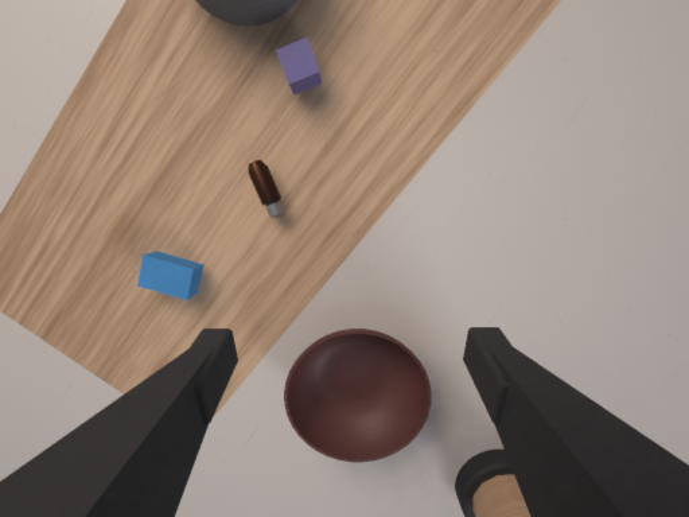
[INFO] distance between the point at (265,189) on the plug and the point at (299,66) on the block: 3.9 inches
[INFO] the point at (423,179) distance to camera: 11.1 inches
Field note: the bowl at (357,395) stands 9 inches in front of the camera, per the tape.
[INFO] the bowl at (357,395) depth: 9 inches
